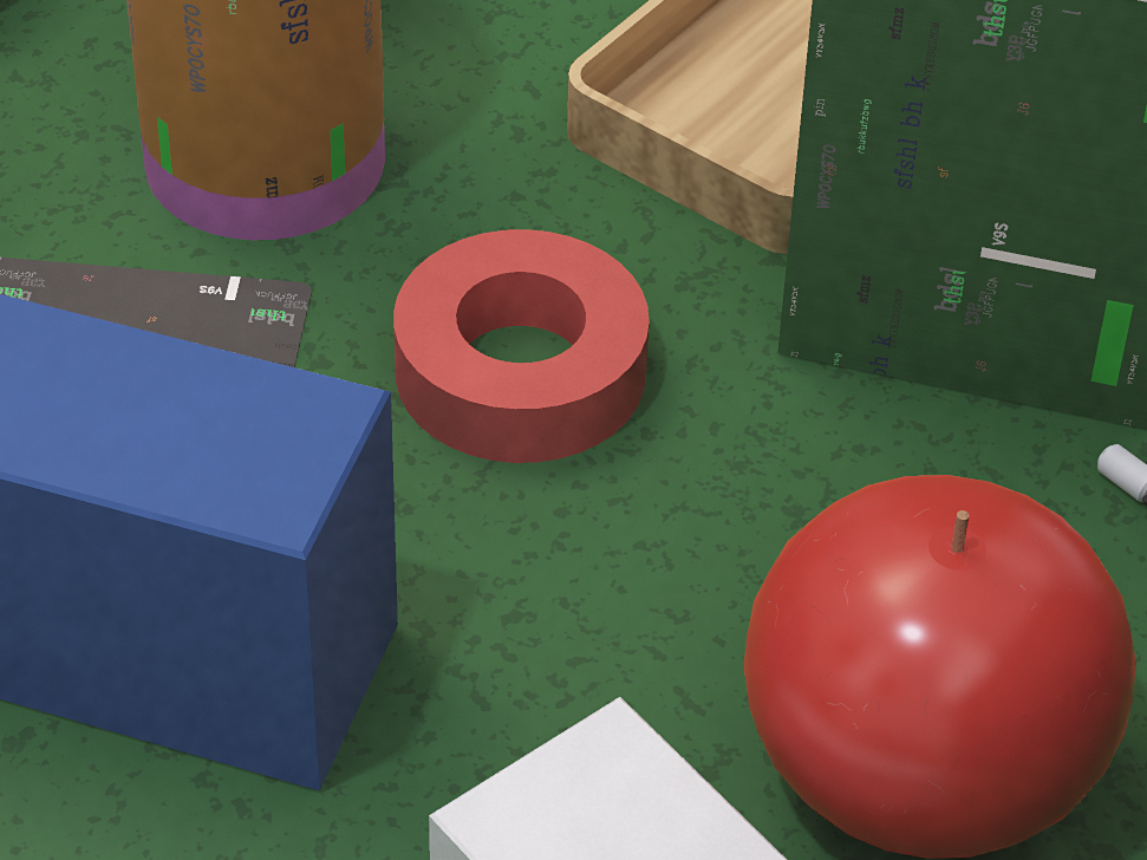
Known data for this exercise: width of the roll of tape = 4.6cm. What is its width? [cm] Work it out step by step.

Physical size: about 4.6 cm (from the question)
Answer: 4.6 cm
